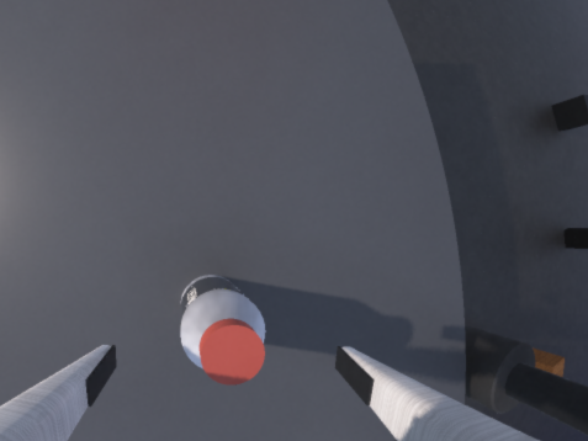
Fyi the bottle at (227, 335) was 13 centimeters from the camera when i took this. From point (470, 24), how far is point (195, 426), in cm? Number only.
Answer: 181.8
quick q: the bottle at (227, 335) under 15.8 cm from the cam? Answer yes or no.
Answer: yes
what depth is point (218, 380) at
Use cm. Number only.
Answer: 12.8
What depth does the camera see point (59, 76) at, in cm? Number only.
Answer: 20
